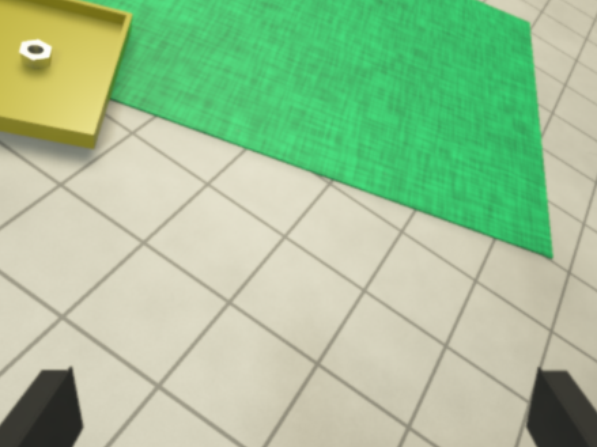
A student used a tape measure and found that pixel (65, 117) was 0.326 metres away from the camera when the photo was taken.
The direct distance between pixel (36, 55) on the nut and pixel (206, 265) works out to 0.175 metres.
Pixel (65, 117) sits 0.326 metres from the camera.
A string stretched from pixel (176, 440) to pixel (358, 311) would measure 0.12 metres.
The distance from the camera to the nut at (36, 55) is 0.348 metres.
